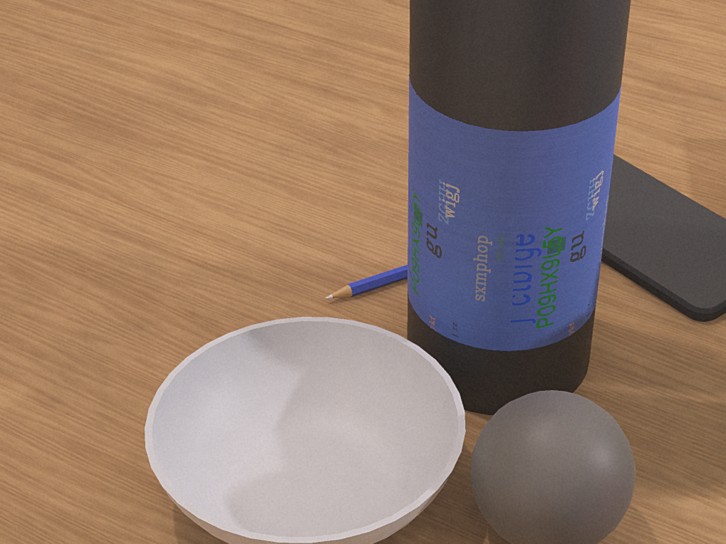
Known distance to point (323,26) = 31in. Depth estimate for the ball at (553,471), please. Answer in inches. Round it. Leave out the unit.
18
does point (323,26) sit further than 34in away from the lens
No.
